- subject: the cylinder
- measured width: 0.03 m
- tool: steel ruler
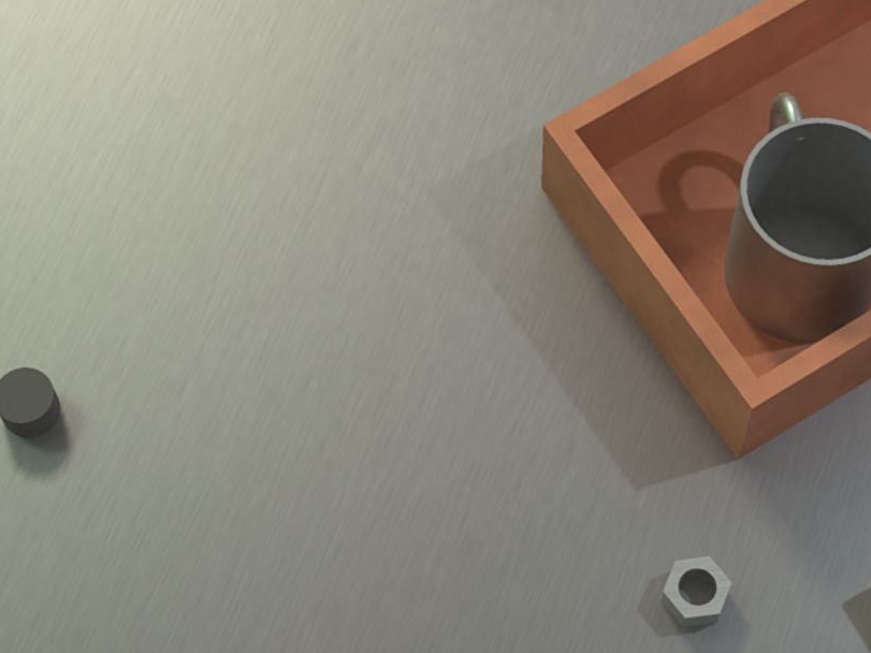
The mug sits 1.23 m from the camera.
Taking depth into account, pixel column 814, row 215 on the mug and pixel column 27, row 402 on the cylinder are 0.42 m apart.
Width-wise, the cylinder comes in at 0.03 m.
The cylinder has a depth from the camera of 1.17 m.
